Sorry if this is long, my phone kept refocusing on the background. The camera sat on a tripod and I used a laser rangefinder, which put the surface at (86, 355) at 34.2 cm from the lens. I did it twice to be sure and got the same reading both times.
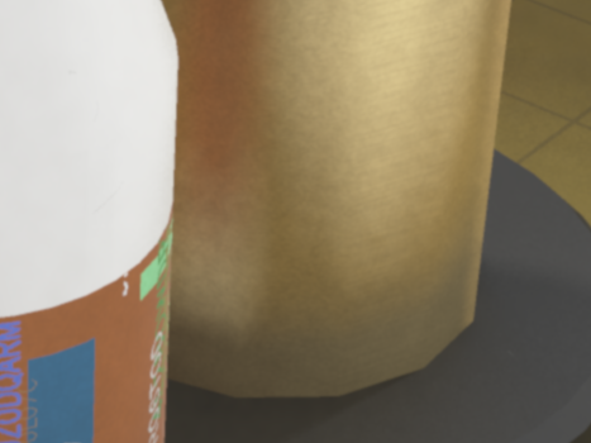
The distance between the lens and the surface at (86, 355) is 34.2 cm.
